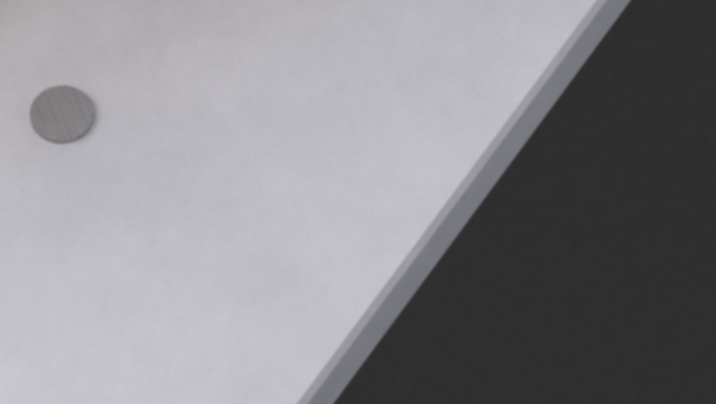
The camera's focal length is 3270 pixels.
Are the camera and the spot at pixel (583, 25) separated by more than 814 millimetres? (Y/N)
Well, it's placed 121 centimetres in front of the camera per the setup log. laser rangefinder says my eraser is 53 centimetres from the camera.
Y
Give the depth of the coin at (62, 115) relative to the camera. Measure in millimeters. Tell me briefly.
The coin at (62, 115) is at a depth of 1180 millimetres.
